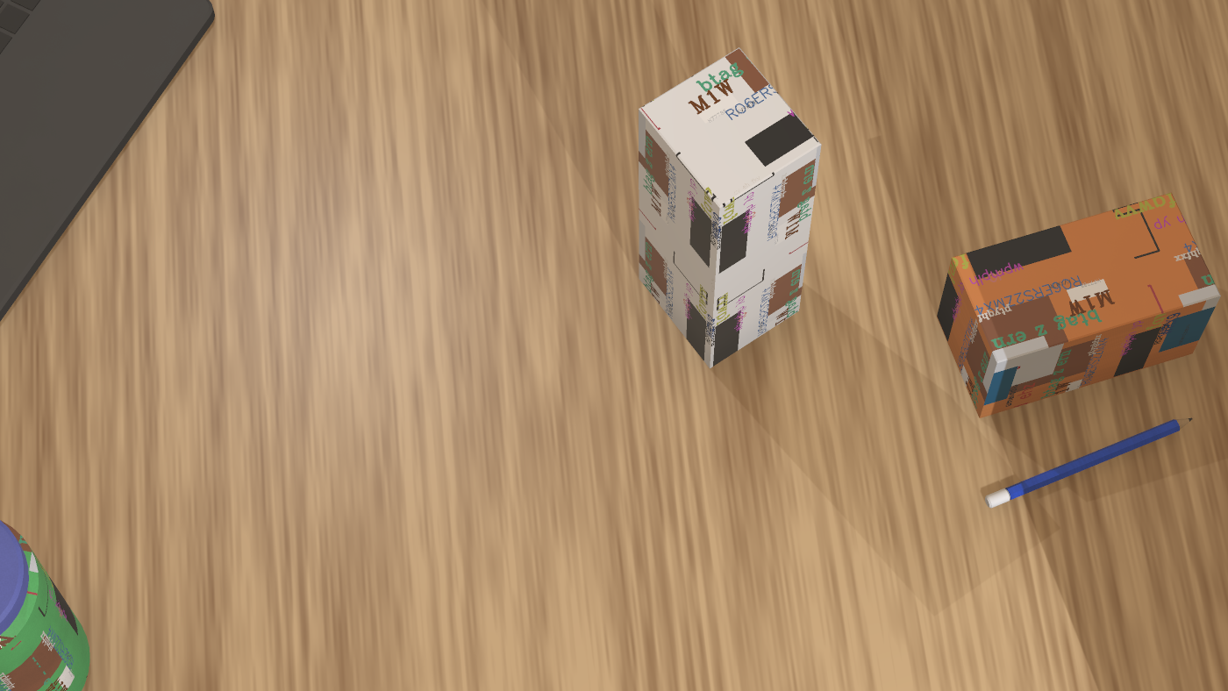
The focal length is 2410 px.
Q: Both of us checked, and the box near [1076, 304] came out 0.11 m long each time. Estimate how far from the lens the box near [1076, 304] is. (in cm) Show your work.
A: True size: about 11.0 cm (as stated)
Endpoints: (948, 343), (1205, 264)
Apparent size = sqrt((1205 - 948)^2 + (343 - 264)^2) = 269 px
Distance from the camera = focal length * true size / apparent size = 2410 * 11.0 / 269 = 98.6 cm
